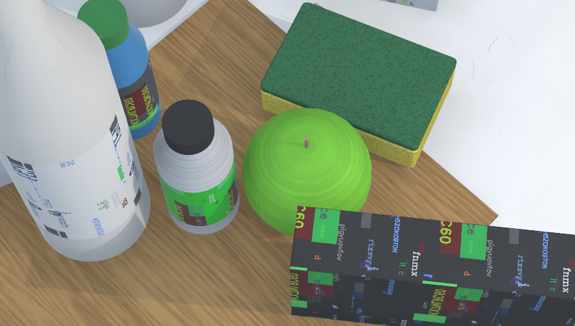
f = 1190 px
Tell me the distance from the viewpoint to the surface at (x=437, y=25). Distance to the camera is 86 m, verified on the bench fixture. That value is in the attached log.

That 86 m doesn't fit this picture. I'd estimate 85.6 cm.

